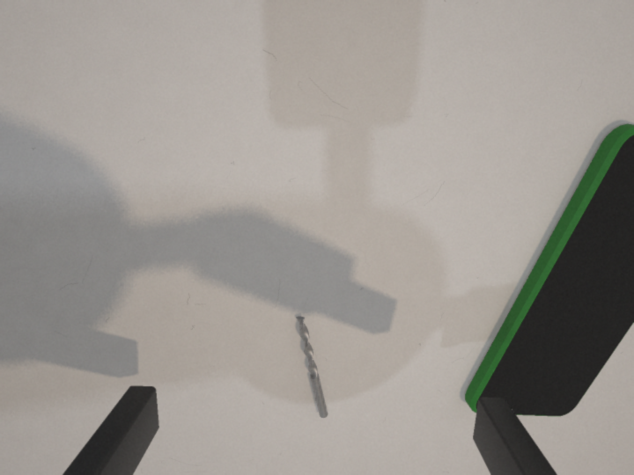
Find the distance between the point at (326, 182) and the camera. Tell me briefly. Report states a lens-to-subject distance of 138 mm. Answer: Depth: 138 mm.
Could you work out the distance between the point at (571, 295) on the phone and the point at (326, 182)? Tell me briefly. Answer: Straight line: 126 mm.
